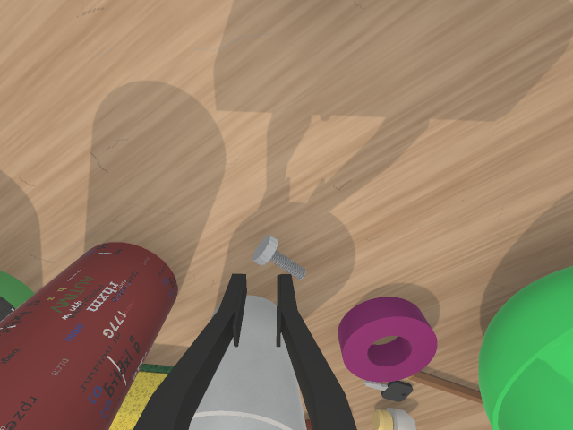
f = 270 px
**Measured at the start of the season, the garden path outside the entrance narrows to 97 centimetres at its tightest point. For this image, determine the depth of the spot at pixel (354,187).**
16.1 centimetres.

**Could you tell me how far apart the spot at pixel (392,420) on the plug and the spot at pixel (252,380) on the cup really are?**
18.5 centimetres.

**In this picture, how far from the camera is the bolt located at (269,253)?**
15.9 centimetres.

